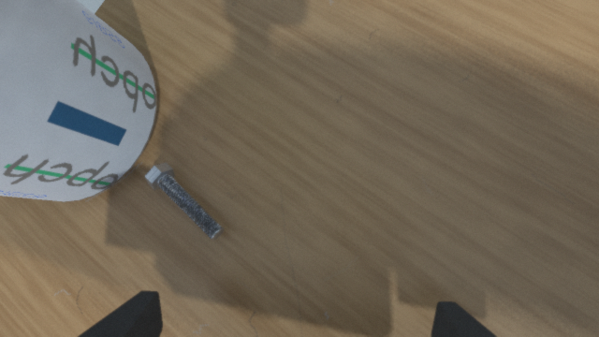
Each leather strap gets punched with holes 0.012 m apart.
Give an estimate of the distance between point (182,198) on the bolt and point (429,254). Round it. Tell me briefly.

~0.09 m

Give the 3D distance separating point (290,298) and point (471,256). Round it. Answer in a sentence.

My estimate is 0.06 m.

